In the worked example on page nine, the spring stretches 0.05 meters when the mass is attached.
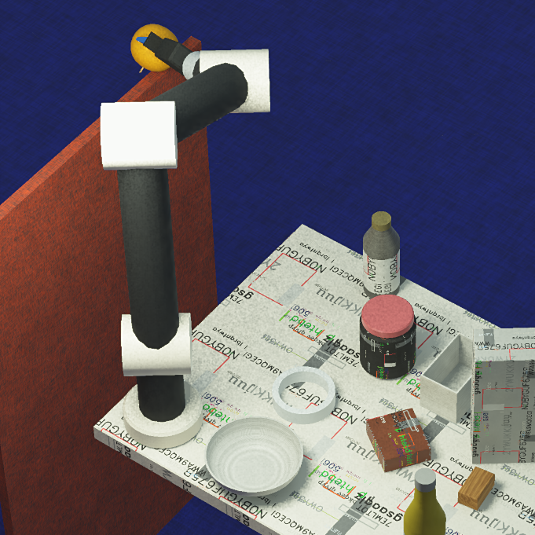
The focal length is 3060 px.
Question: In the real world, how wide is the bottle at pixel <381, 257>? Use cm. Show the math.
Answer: Distance from the camera: about 469.1 cm
Edge pixels: (363, 254), (399, 254)
Size in pixels = 399 - 363 = 36 px
Actual size = distance from the camera * size in pixels / focal length = 469.1 * 36 / 3060 = 5.5 cm
